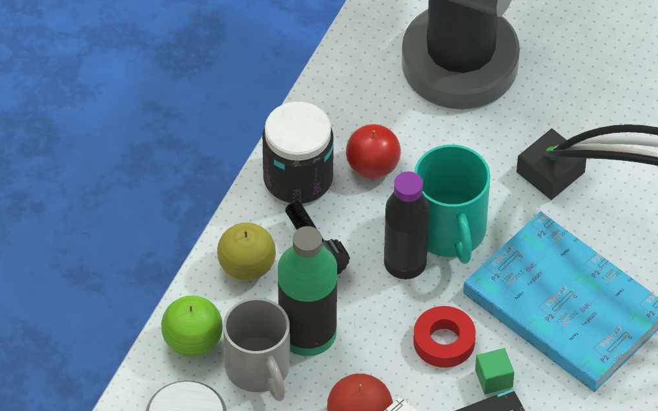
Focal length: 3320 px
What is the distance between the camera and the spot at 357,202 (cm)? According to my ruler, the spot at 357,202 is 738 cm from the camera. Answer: 738 cm
